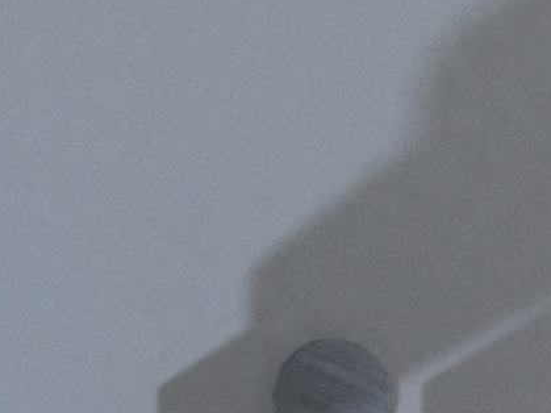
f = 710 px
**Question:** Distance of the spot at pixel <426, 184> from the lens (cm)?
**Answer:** 15.3 centimeters

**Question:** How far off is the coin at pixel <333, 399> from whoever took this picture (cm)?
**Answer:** 14.6 centimeters

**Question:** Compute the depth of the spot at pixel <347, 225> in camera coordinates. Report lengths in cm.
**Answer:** 15.1 centimeters

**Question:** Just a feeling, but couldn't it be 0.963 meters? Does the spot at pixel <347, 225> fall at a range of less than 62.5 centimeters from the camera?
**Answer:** yes

